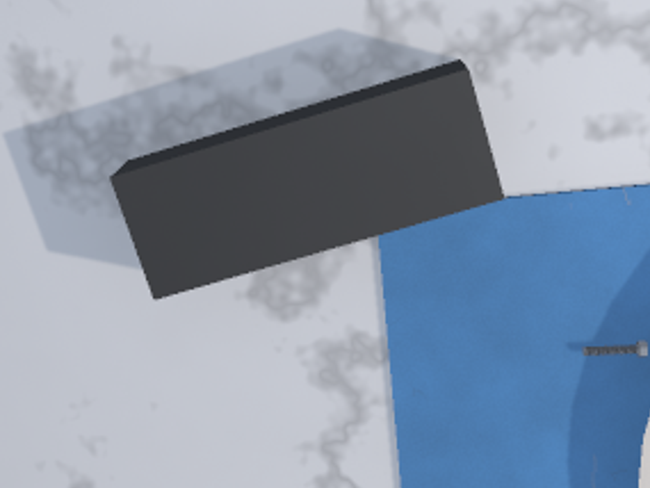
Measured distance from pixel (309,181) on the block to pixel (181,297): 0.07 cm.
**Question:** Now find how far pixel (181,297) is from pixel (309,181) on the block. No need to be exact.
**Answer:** It looks closer to 0.07 m, so I'd double-check that 0.07 cm.

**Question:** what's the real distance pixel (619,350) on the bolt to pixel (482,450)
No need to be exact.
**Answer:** 0.06 m

